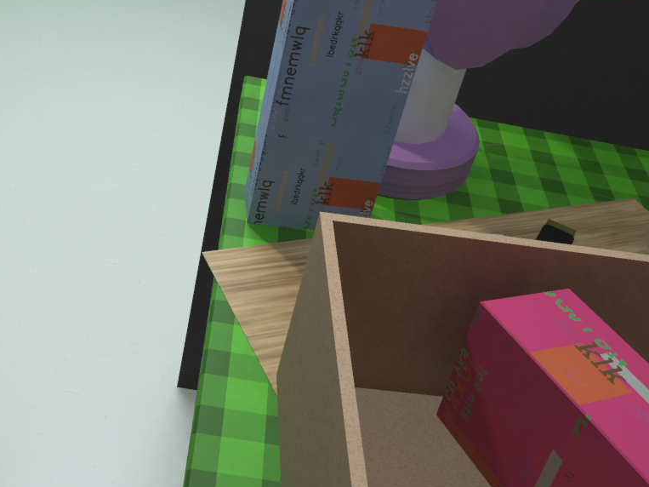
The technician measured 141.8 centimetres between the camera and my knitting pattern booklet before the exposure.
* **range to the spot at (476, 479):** 51 centimetres
